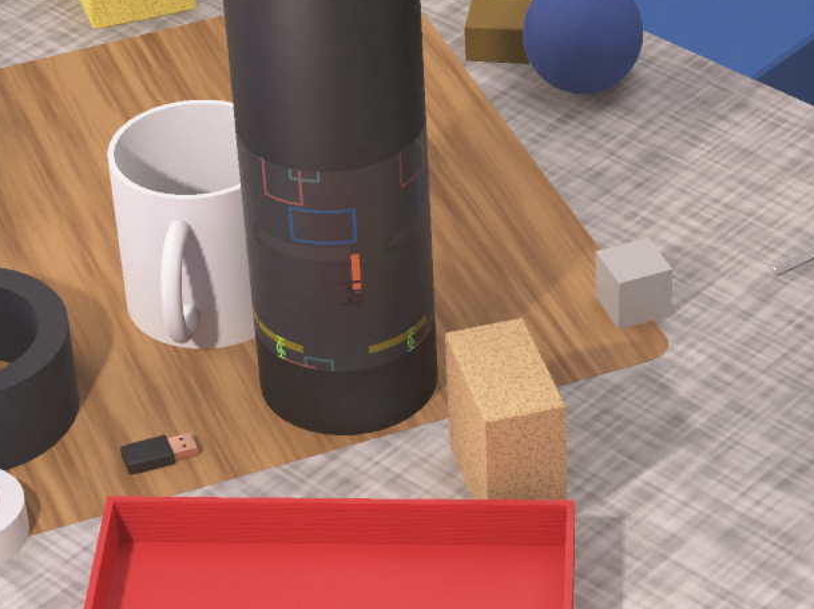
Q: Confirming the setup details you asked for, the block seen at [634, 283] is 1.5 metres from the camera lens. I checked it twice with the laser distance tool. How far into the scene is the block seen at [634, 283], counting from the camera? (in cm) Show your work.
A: Distance ~ 150.0 cm (your figure)
Answer: 150.0 cm
